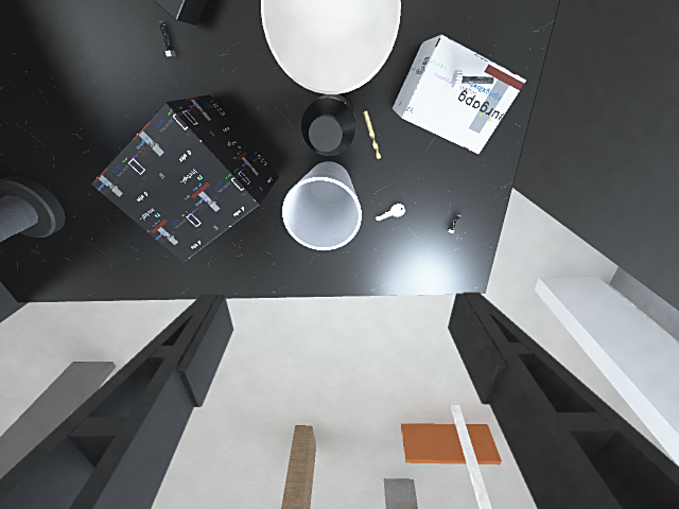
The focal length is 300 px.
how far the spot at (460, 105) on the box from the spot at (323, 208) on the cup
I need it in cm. 20 cm
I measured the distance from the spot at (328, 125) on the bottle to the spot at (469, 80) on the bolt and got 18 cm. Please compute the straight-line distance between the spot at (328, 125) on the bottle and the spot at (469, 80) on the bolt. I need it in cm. 18 cm
